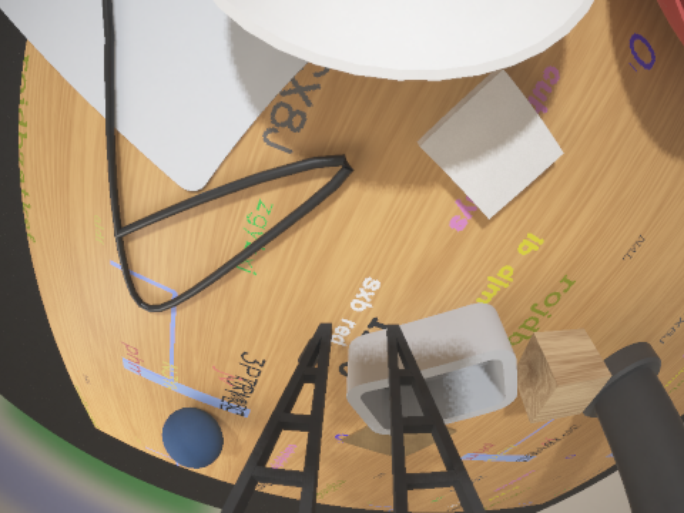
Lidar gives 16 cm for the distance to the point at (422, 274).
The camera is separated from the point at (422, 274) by 16 cm.
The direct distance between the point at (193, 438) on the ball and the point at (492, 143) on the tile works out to 27.7 cm.
